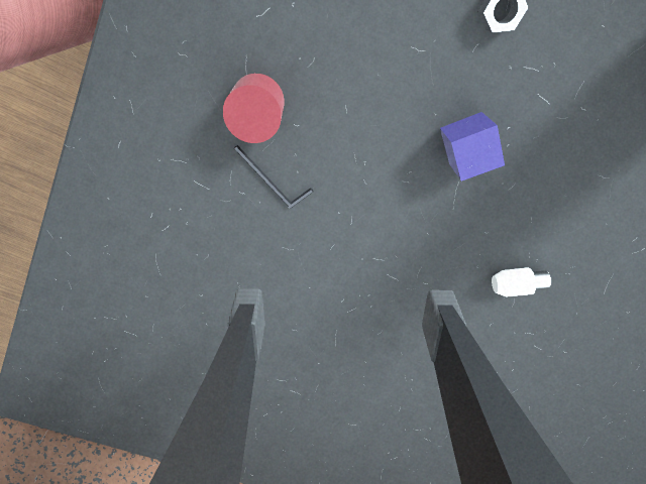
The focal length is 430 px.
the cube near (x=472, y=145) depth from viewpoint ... 0.238m
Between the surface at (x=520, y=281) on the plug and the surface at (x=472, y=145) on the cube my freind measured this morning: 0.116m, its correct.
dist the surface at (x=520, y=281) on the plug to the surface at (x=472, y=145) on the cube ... 0.116m
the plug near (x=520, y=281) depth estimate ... 0.297m
